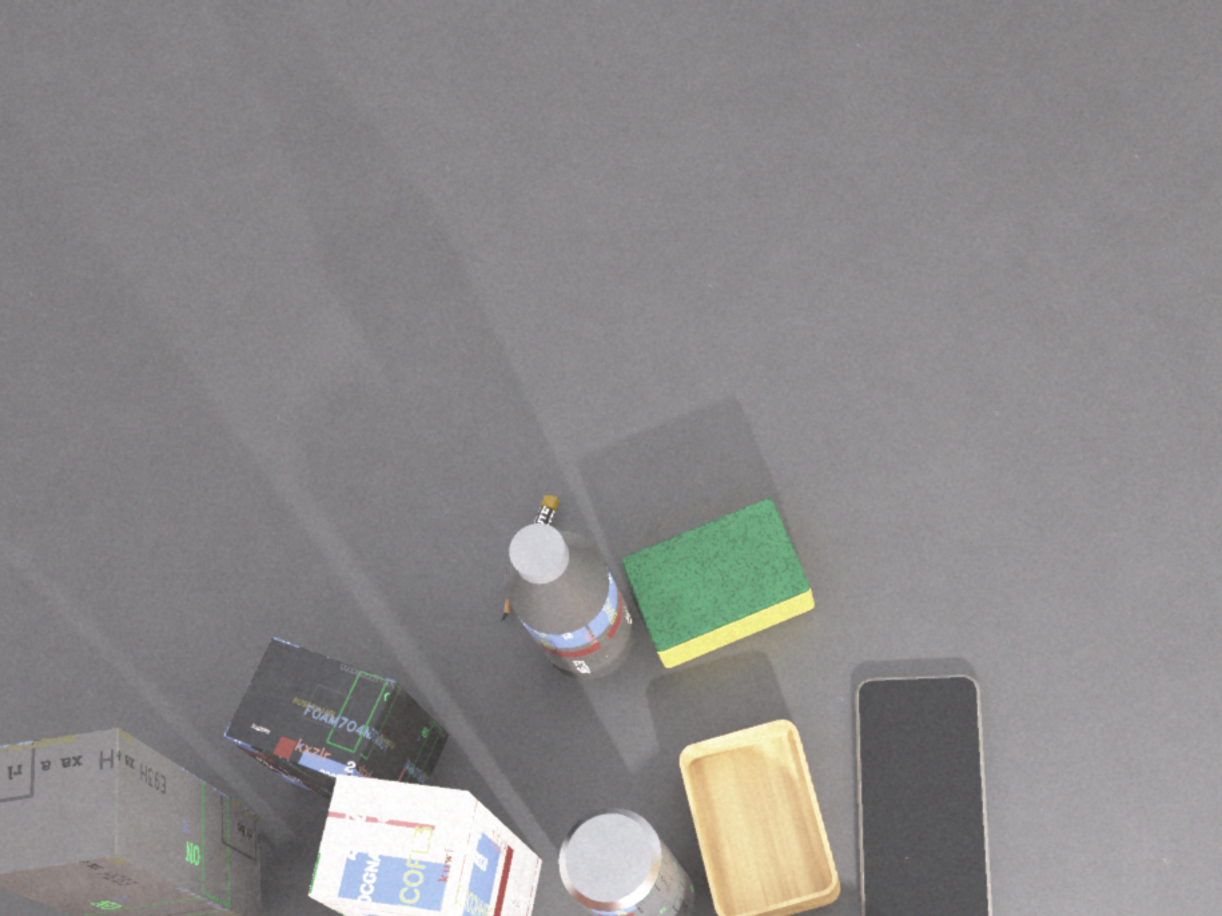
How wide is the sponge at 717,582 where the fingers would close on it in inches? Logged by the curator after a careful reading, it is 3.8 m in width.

About 3.8 in, going by the photo. Is 3.8 m a typo?

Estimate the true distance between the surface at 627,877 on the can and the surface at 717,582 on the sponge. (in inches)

~8.5 in

